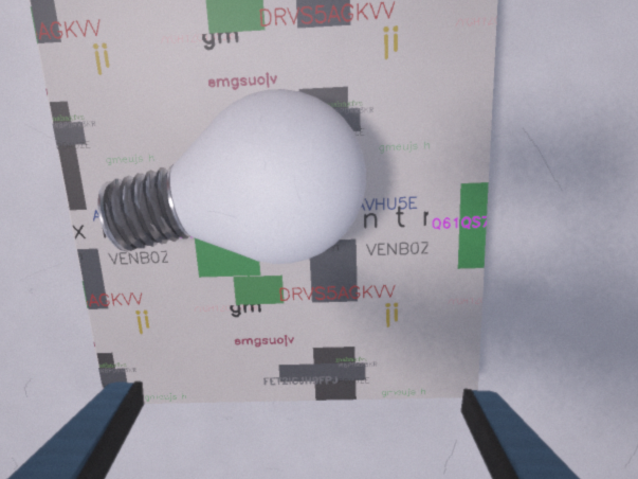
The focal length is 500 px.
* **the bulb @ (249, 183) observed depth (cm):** 14.1
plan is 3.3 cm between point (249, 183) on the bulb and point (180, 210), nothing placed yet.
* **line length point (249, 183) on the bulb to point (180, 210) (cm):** 3
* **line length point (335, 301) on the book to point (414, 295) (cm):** 3.3
